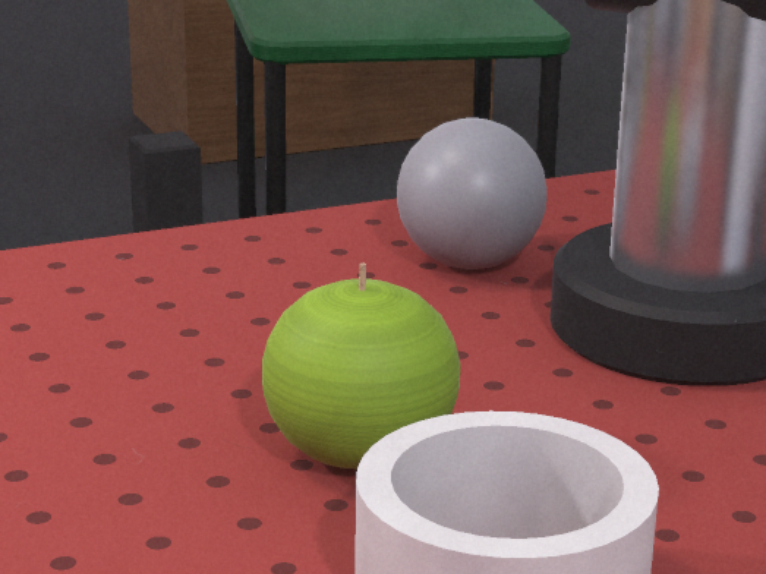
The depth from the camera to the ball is 32 inches.
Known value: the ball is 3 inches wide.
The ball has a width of 3 inches.
